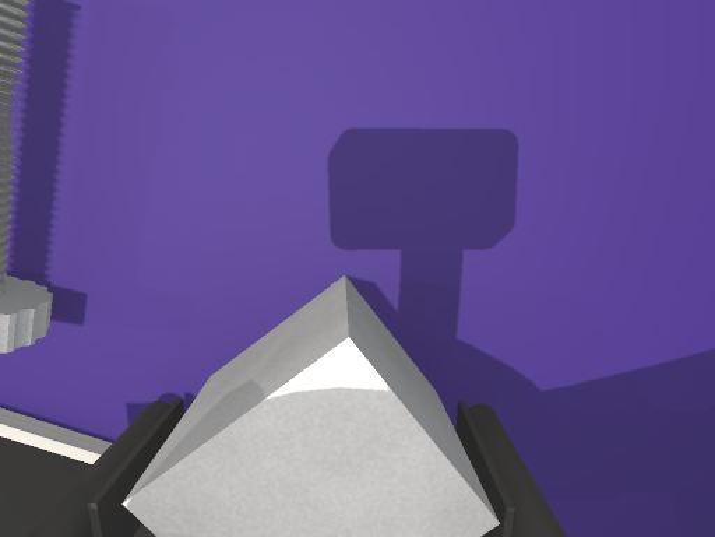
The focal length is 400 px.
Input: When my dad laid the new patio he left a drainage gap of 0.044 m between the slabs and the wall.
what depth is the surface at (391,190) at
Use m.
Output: 0.1 m.
